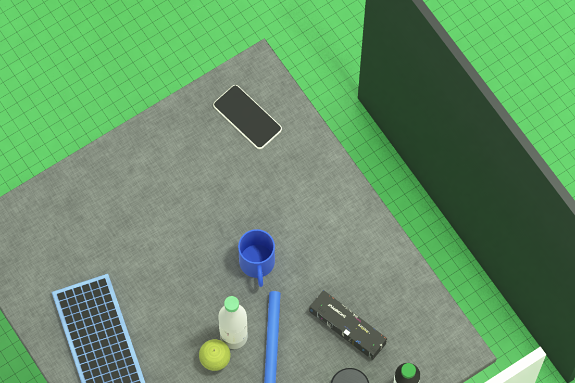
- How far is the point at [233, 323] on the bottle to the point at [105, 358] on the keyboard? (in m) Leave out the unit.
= 0.32
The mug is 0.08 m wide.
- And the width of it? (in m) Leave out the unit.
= 0.08
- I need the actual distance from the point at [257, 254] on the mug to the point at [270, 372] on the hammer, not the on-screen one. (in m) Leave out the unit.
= 0.29
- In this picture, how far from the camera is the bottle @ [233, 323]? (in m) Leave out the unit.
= 4.77
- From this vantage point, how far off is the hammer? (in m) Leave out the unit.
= 4.87
